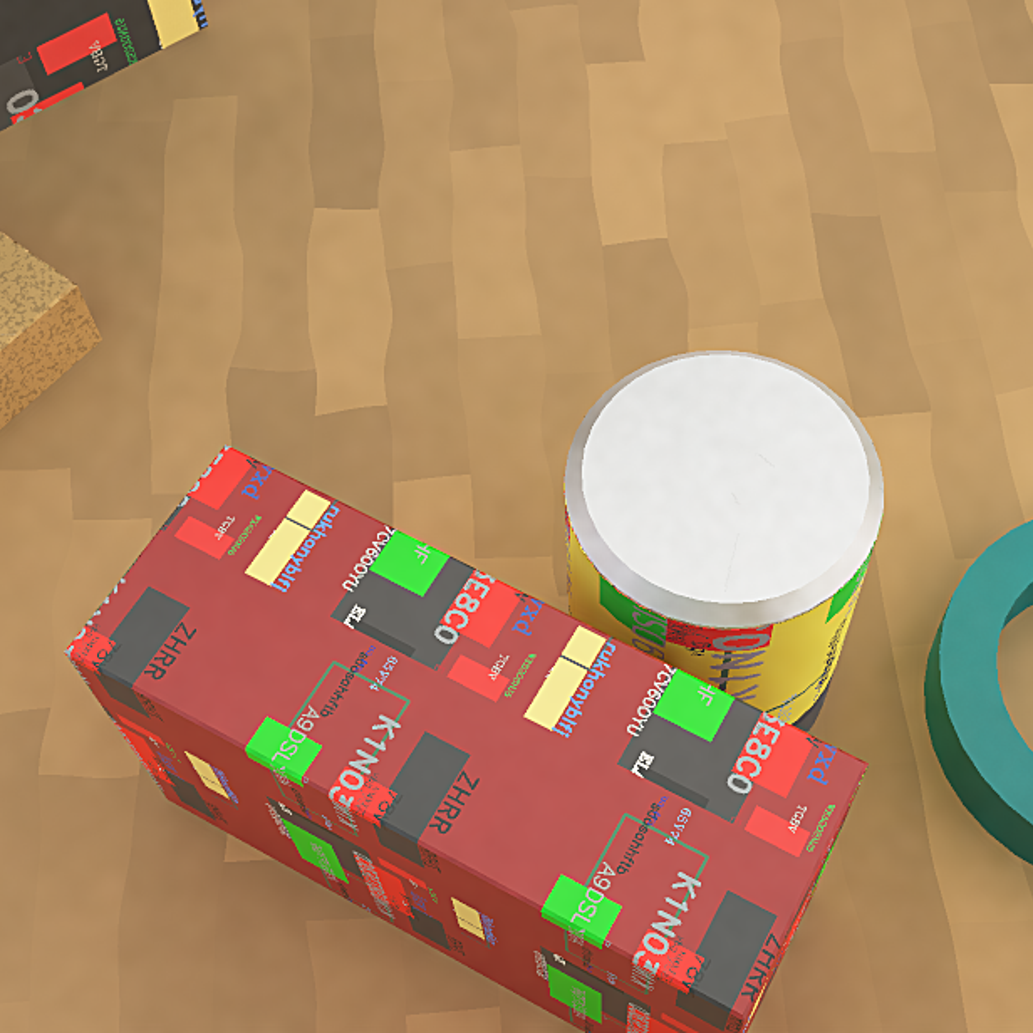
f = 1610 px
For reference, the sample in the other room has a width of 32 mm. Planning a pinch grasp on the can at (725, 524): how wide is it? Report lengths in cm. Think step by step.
Distance from the camera ≈ 36.6 cm
Edges: (566, 471), (865, 570)
Span in the image = √((865 − 566)² + (570 − 471)²) = 315 px
Physical span = distance from the camera × span in the image / focal length = 36.6 × 315 / 1610 = 7.2 cm
